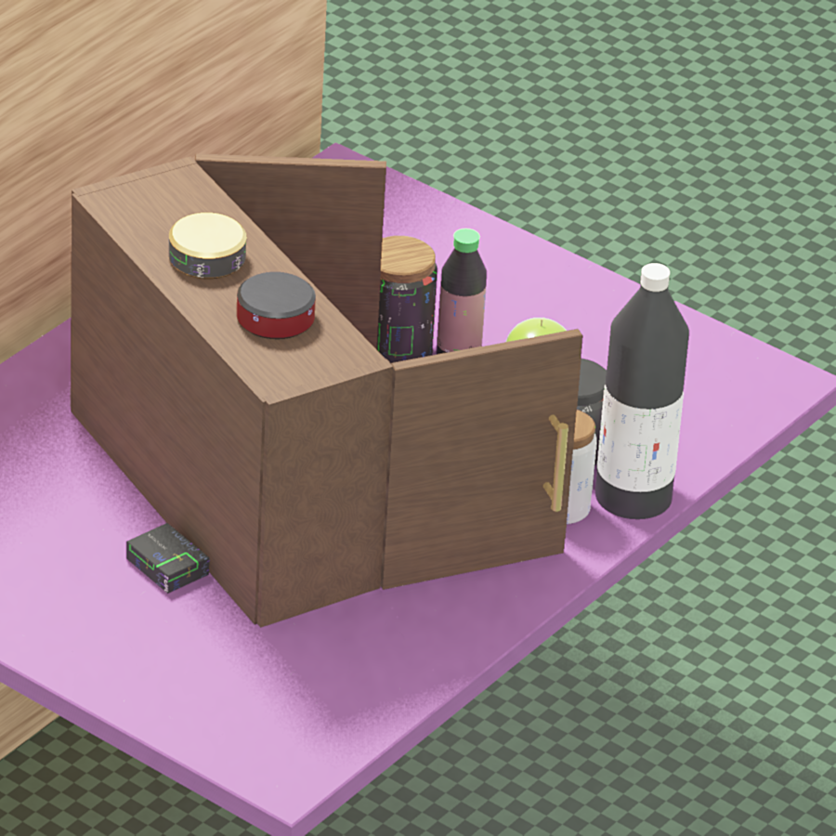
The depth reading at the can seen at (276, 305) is 16 ft.
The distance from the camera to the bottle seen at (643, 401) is 17 ft.
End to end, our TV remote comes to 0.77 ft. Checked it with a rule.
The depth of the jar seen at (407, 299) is 18 ft.
